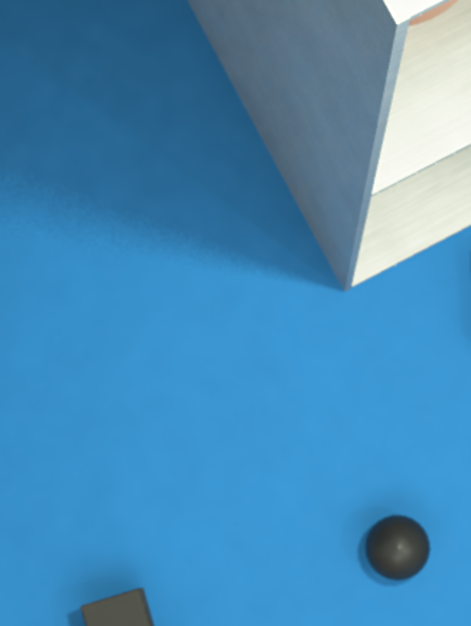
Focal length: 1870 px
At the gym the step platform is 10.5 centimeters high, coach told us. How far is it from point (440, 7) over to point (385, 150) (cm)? I'd say 7.9 cm.
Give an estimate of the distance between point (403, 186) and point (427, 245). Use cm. Approximately 4.5 cm.
